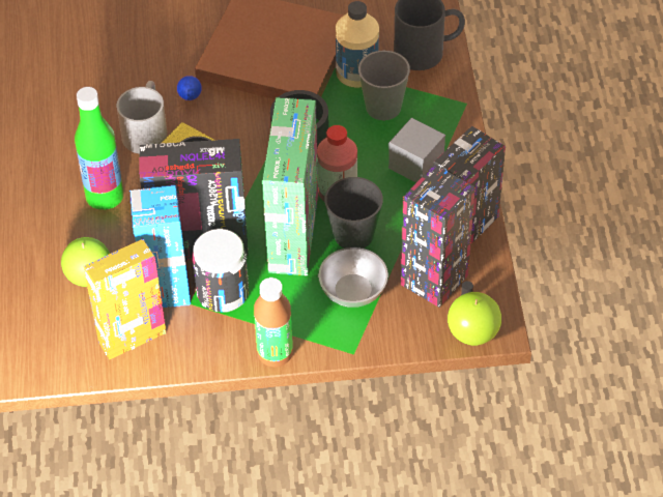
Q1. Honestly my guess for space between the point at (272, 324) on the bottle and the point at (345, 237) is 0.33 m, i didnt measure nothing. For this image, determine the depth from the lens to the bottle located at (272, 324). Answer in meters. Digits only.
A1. 2.51

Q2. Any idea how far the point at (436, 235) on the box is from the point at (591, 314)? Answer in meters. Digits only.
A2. 1.1

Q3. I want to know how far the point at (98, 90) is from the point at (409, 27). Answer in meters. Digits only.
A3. 0.52

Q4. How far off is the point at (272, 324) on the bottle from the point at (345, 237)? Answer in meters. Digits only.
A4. 0.24

